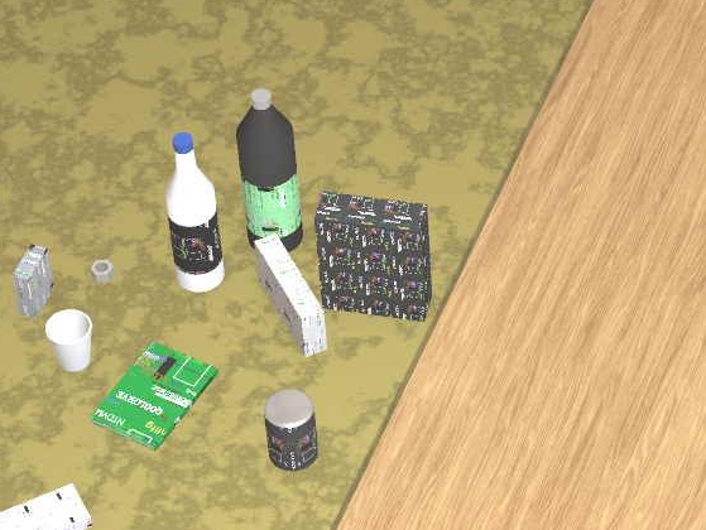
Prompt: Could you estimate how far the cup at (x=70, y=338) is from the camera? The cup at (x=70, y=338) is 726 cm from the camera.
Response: 726 cm

